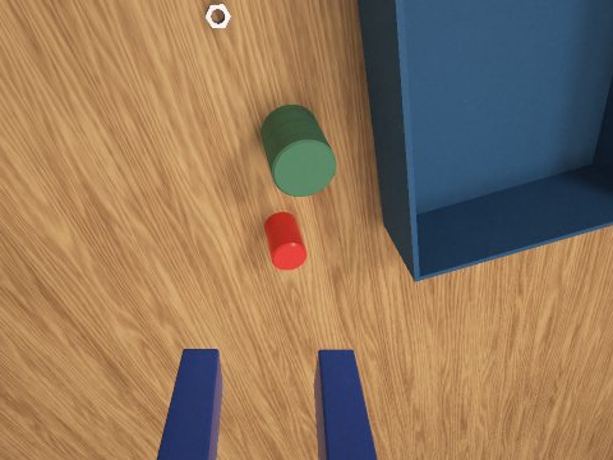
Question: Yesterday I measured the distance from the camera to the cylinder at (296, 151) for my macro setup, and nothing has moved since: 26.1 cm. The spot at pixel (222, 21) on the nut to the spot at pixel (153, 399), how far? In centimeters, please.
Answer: approximately 35.3 cm

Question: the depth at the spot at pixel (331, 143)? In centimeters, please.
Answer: approximately 32 cm

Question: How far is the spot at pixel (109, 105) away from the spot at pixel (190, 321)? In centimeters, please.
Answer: approximately 19.5 cm

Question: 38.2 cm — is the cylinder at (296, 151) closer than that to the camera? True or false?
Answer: true

